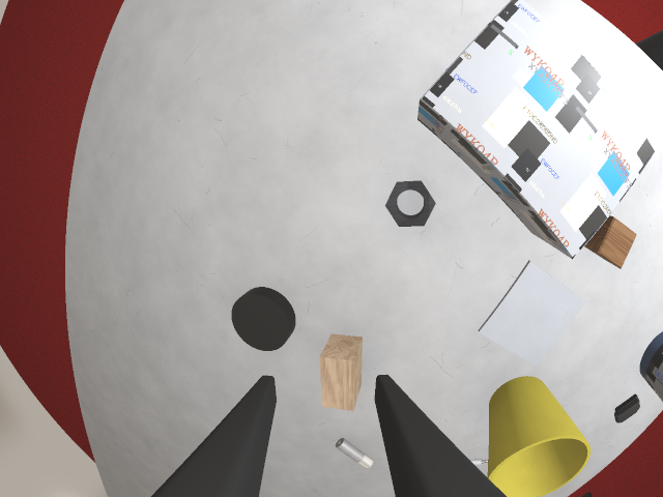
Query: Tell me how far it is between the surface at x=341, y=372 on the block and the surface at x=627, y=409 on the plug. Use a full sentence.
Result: Going straight from the surface at x=341, y=372 on the block to the surface at x=627, y=409 on the plug covers 34.2 cm.
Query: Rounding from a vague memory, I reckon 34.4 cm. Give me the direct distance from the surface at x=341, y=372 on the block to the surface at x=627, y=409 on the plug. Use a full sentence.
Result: The surface at x=341, y=372 on the block and the surface at x=627, y=409 on the plug are 34.2 cm apart.
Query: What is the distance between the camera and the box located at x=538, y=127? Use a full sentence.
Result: The distance between the lens and the box located at x=538, y=127 is 13.4 cm.
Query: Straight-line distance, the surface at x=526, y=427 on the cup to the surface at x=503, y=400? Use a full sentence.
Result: A straight line from the surface at x=526, y=427 on the cup to the surface at x=503, y=400 would be 5.2 cm long.
